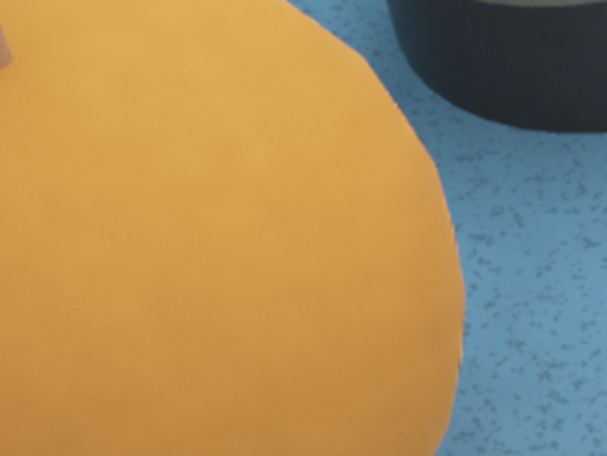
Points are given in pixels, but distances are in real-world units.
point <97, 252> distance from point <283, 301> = 1.8 cm.
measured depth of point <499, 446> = 38.3 cm.
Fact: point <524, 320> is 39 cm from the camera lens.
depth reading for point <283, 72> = 33.7 cm.
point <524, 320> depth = 39 cm.
